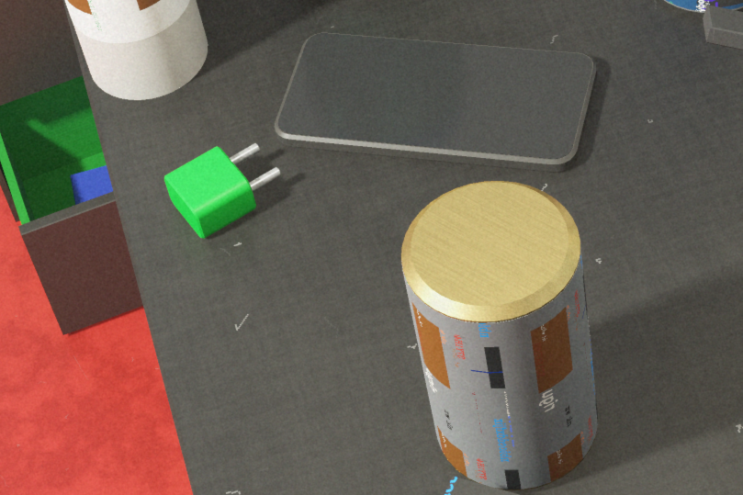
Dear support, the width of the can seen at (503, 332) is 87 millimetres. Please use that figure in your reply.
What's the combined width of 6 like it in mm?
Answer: 522 mm
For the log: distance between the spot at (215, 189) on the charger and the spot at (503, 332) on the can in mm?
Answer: roughly 303 mm
